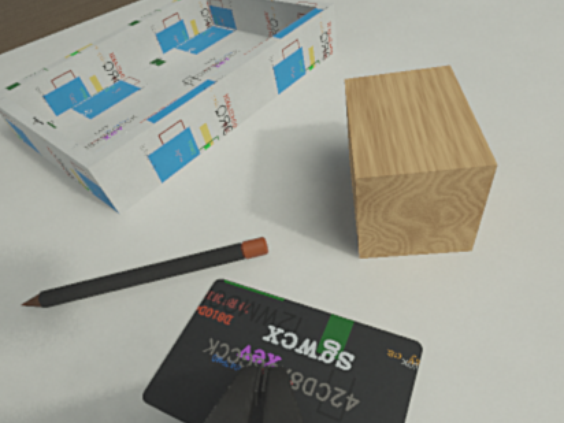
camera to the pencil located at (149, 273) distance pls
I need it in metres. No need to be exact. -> 0.17
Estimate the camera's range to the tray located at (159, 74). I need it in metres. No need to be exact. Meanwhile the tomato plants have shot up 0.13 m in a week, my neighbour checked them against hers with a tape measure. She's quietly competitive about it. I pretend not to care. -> 0.31
